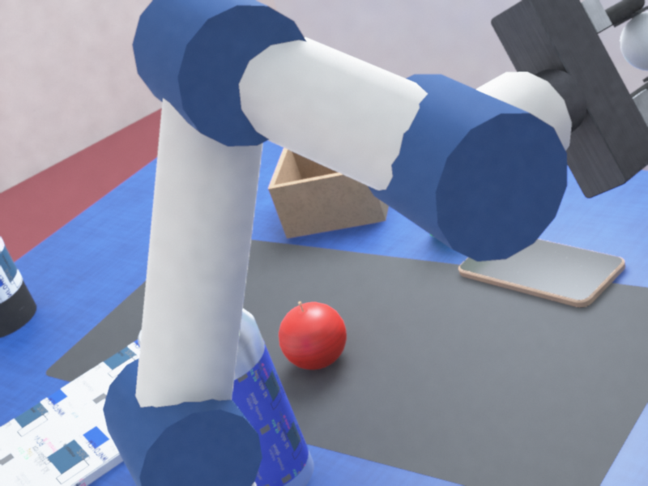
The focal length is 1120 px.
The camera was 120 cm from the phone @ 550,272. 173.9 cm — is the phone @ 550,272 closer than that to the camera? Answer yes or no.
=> Yes
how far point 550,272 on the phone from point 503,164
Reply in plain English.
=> Between point 550,272 on the phone and point 503,164, the distance is 59.1 cm.
